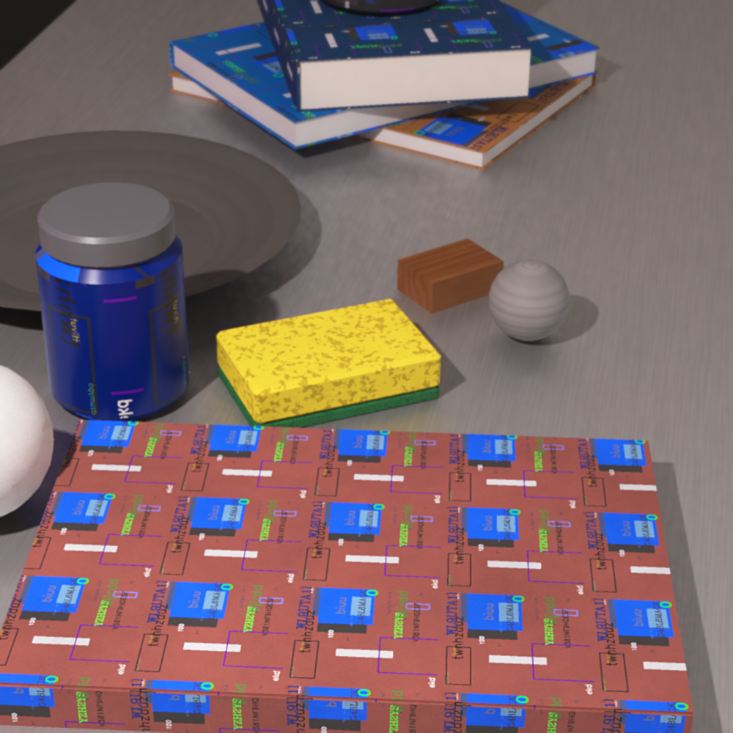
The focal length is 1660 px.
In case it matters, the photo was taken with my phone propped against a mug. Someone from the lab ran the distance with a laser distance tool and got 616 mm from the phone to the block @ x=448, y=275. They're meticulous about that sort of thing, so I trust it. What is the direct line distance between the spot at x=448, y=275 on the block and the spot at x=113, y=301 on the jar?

Roughly 144 mm.

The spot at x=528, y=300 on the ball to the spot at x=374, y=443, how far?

Roughly 96 mm.

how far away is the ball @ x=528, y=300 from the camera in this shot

Roughly 582 mm.

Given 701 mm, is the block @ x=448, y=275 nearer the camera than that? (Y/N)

Y.

